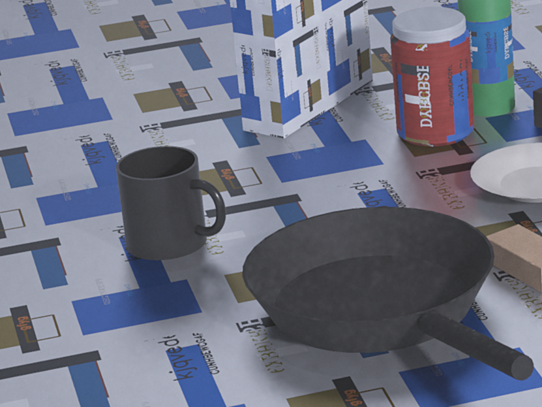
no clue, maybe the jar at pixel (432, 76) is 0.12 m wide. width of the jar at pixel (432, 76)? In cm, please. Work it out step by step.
Depth ≈ 232.2 cm
Edges: (393, 79), (470, 74)
Apparent size = √((470 - 393)² + (79 - 74)²) = 77 px
Focal length ≈ 2100 px
Actual size = depth · apparent size / focal length = 232.2 · 77 / 2100 = 8.5 cm
